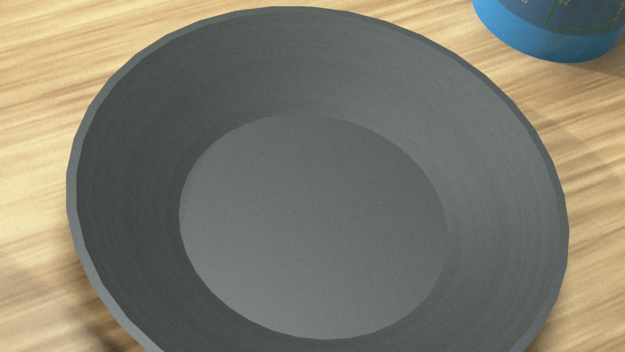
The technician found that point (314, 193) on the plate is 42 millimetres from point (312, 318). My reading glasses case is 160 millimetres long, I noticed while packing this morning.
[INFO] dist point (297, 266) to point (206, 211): 31 millimetres.
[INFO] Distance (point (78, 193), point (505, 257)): 119 millimetres.
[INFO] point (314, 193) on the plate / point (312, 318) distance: 42 millimetres.
